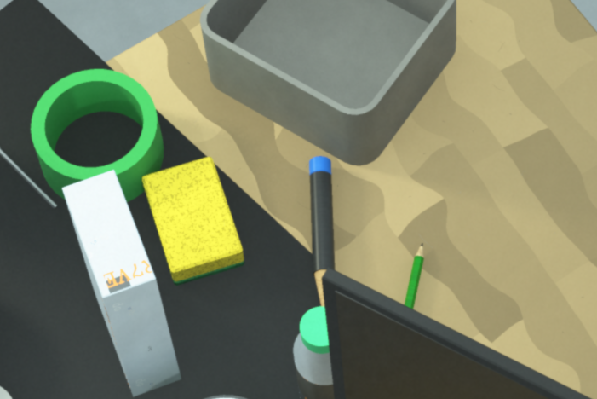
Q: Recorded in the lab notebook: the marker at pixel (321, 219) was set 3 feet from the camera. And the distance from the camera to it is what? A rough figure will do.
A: 3 feet
